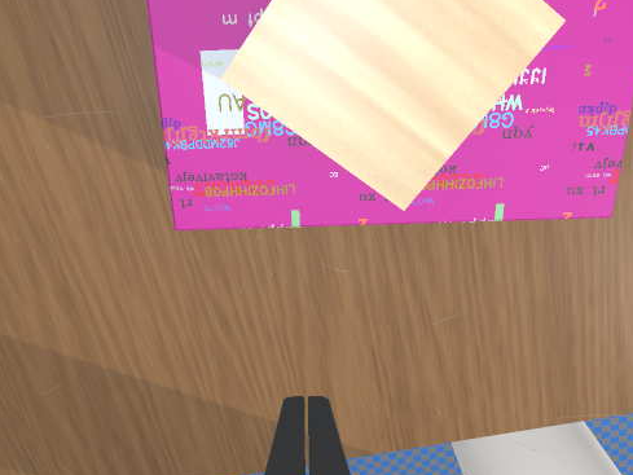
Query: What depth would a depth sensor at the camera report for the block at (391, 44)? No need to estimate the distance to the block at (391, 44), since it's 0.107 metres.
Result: 0.107 metres.
